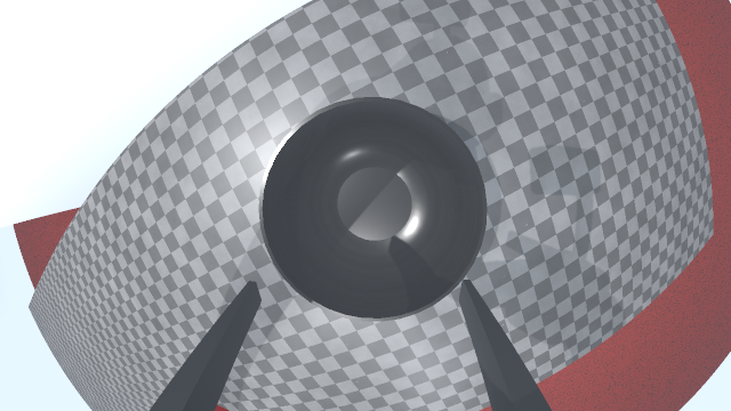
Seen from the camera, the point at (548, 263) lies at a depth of 246 mm.
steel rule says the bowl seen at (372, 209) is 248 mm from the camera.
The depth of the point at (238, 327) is 101 mm.
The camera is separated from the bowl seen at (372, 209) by 248 mm.
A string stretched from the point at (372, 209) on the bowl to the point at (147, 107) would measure 810 mm.
